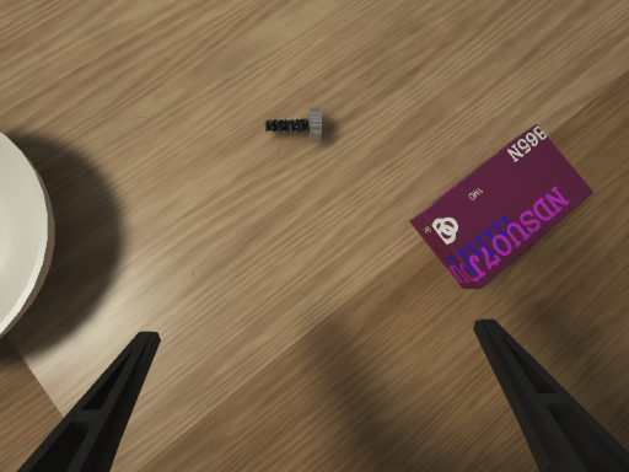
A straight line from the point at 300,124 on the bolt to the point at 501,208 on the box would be 12.2 centimetres long.
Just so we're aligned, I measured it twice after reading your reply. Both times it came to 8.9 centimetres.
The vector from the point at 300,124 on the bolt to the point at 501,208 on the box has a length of 8.9 centimetres.
